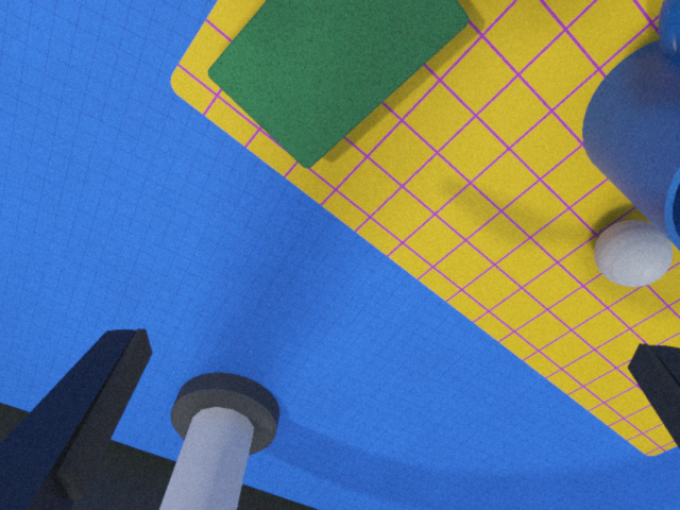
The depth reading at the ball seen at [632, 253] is 26.4 centimetres.
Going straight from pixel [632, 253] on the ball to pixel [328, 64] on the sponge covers 19.6 centimetres.
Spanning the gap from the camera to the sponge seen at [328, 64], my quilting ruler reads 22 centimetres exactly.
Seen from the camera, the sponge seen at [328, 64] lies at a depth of 22 centimetres.
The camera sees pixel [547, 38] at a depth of 23.2 centimetres.
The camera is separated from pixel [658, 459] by 41.4 centimetres.
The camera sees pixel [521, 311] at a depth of 32.9 centimetres.
